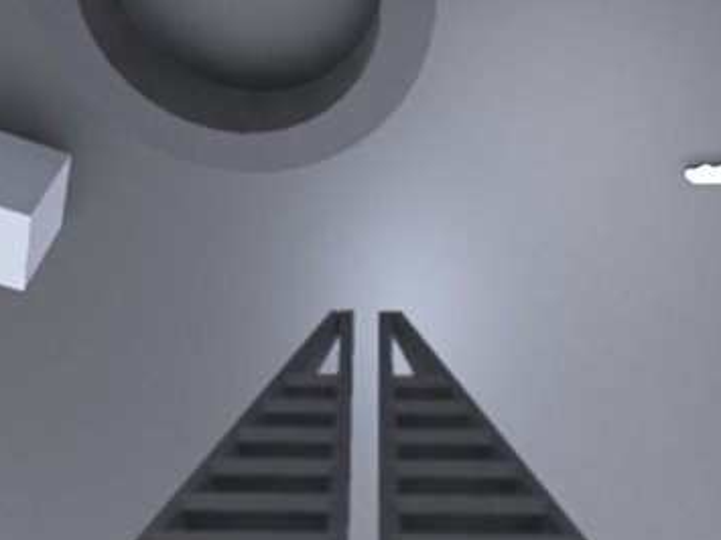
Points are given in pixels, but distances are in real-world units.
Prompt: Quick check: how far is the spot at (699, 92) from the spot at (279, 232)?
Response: Roughly 14.3cm.

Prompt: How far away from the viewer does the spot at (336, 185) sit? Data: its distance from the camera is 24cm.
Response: That's given as 24cm.

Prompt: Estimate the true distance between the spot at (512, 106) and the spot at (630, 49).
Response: 3.6cm

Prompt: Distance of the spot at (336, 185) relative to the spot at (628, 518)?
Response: It comes to 25.3cm.

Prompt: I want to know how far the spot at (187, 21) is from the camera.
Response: 20.3cm from the camera.

